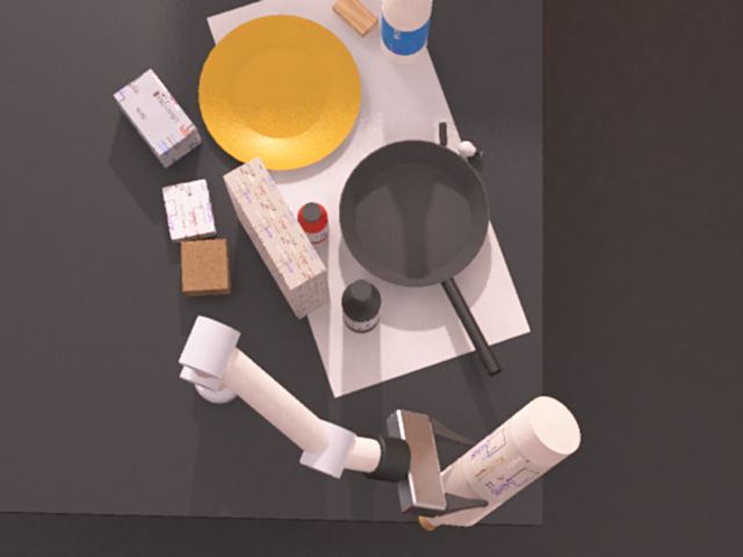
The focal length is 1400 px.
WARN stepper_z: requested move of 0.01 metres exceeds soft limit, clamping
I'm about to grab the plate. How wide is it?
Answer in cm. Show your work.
Distance ≈ 228.1 cm
Edge pixels: (199, 92), (360, 92)
Size in the image = 360 − 199 = 161 px
Physical size = distance × size in the image ÷ focal length = 228.1 × 161 ÷ 1400 = 26.2 cm
